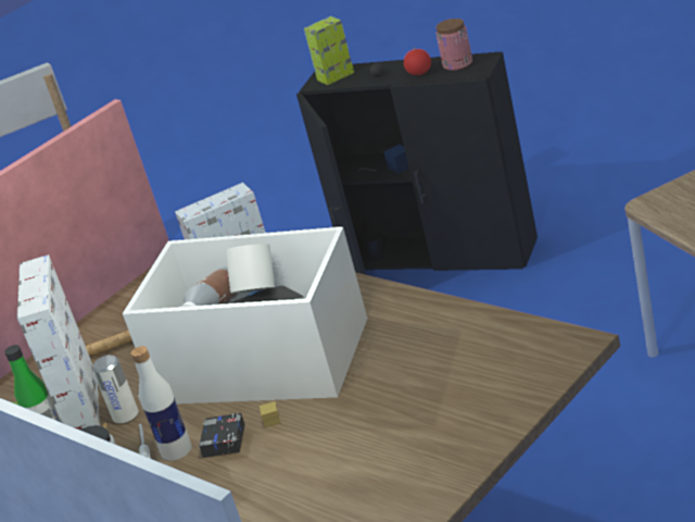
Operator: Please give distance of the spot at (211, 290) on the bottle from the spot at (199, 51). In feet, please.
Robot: About 12.8 ft
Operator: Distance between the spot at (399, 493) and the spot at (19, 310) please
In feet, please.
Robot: About 2.6 ft
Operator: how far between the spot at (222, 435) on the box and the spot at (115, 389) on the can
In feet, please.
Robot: About 0.8 ft
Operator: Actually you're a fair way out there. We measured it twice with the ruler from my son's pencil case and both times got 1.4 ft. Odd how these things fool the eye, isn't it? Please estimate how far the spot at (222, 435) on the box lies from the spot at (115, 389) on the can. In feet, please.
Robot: 1.4 ft
